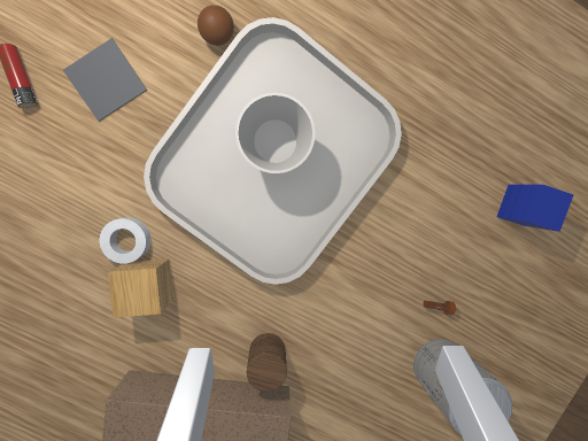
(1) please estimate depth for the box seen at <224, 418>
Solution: 42.7 centimetres
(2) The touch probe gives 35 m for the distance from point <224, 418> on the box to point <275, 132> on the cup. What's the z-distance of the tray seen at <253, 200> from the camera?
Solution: 46.9 centimetres
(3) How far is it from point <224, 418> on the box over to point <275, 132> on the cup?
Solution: 35 m can't be right. It looks like about 35.4 centimetres.
